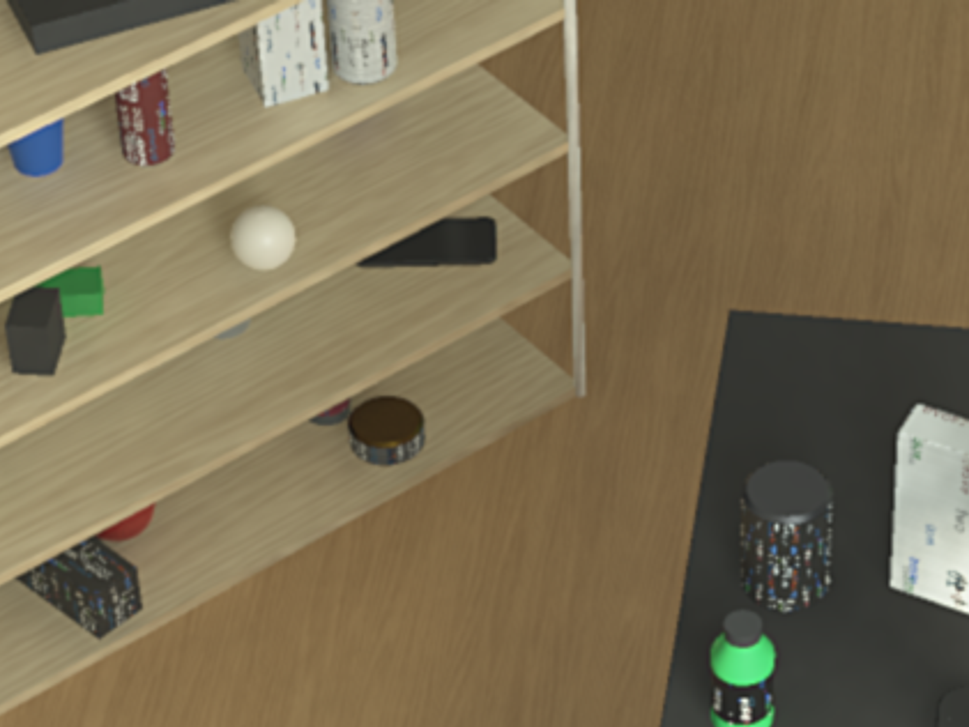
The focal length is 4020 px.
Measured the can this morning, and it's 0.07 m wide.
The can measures 0.07 m across.
